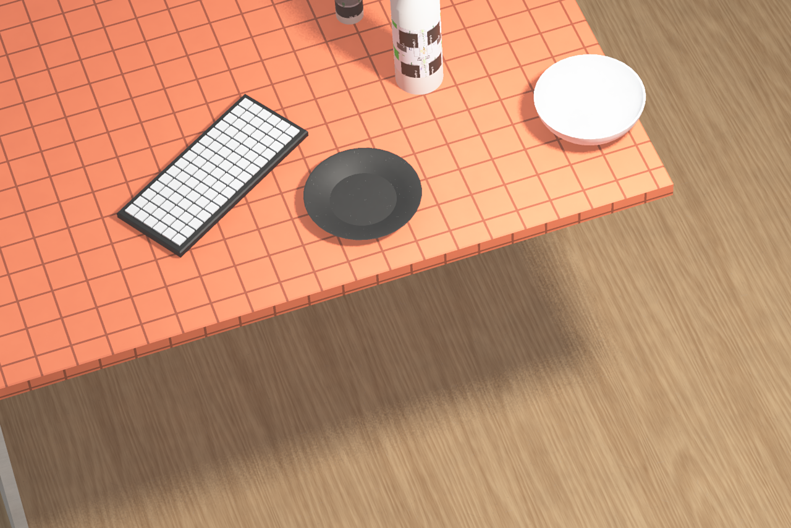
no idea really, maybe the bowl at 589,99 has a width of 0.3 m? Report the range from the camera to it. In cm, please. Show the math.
Actual size ~ 17.1 cm
Endpoints: (534, 99), (644, 99)
Size in the image = 644 - 534 = 110 px
Focal length ~ 2830 px
Depth = focal length * actual size / size in the image = 2830 * 17.1 / 110 = 439.9 cm
